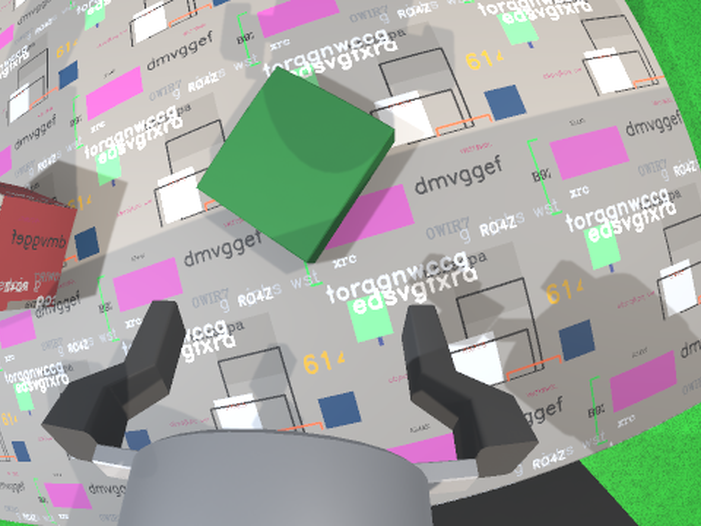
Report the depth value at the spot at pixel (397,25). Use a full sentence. The camera is separated from the spot at pixel (397,25) by 9.9 inches.
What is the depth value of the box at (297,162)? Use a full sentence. The camera sees the box at (297,162) at a depth of 9.1 inches.
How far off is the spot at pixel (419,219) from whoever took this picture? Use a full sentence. The range from the camera to the spot at pixel (419,219) is 9.7 inches.
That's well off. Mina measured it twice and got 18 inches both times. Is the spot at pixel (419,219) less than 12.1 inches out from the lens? No.
